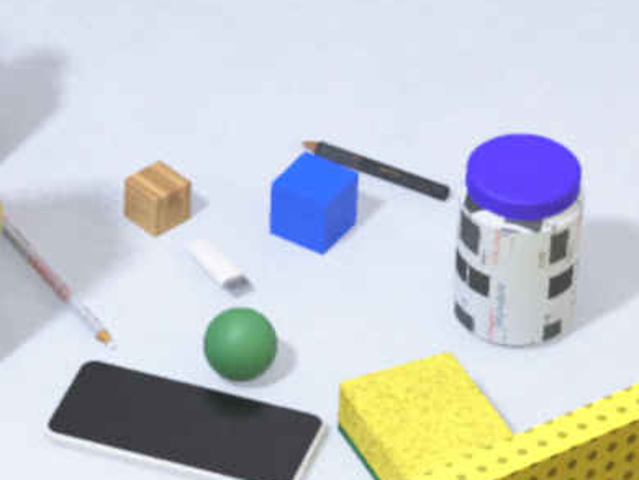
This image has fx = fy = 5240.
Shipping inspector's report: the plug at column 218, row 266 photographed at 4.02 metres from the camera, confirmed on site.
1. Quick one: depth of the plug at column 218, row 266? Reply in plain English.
The camera depth at the plug at column 218, row 266 is 4.02 metres.
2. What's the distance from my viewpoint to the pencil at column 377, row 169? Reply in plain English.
In camera coordinates, the pencil at column 377, row 169 has a depth of 4.13 metres.
